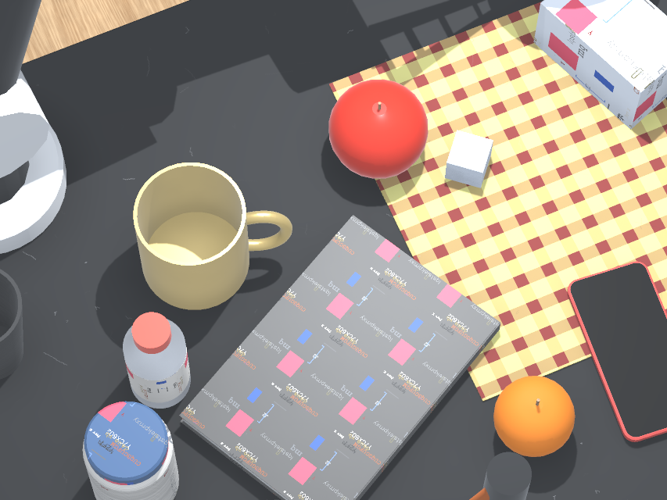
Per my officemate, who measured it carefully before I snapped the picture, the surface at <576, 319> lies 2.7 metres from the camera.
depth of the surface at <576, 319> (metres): 2.7
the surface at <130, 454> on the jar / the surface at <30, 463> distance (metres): 0.2
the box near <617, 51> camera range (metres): 2.7
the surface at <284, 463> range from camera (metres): 2.6
